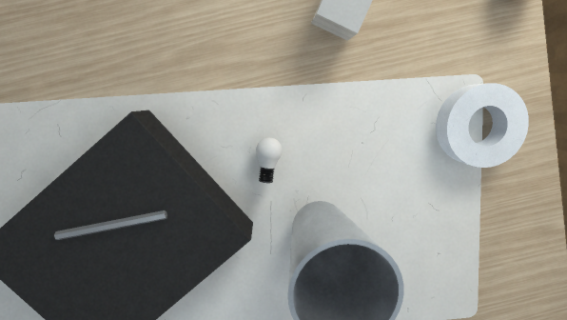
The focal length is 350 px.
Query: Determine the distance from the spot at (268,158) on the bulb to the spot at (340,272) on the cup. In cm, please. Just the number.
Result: 10
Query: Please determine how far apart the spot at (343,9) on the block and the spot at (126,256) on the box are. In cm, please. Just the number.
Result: 24
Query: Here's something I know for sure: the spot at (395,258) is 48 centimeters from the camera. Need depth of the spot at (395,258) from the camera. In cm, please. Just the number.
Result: 48
